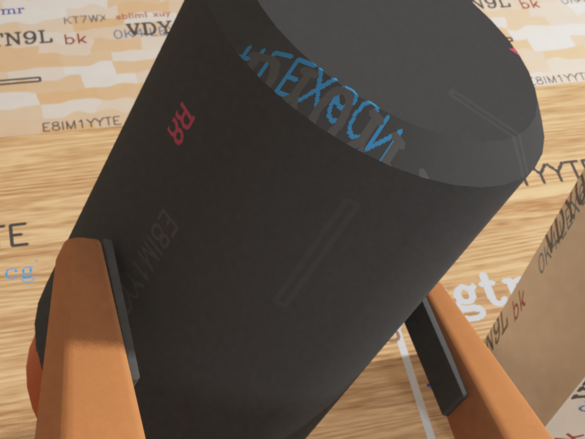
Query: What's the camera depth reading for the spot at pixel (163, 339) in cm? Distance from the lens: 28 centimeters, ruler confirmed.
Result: The depth is 28 centimeters.
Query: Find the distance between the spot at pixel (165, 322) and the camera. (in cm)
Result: Depth: 27.7 centimeters.
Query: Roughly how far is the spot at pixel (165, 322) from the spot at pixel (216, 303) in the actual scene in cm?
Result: Straight line: 1.9 centimeters.
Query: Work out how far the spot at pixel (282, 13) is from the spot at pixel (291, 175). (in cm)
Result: Straight line: 3.8 centimeters.
